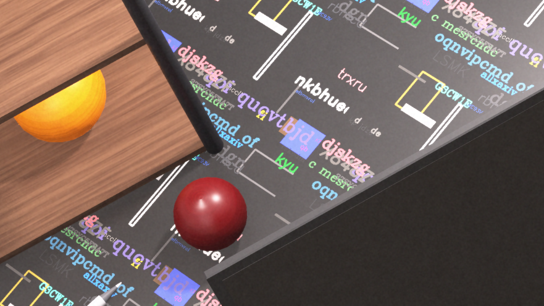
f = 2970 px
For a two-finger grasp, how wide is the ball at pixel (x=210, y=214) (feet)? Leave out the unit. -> 0.2
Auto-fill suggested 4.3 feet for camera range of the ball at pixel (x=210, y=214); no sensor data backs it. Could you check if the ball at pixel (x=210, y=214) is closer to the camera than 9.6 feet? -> yes
